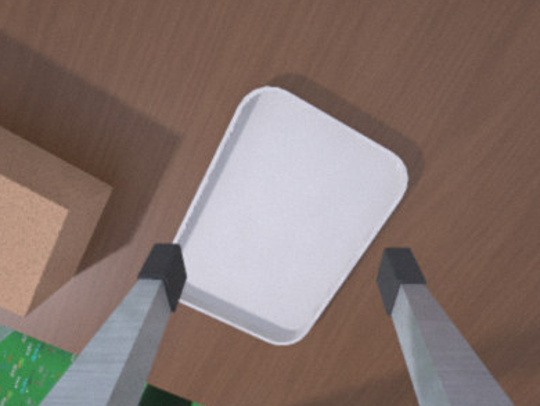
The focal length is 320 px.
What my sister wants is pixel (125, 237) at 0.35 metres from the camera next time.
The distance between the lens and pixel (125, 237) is 0.37 metres.
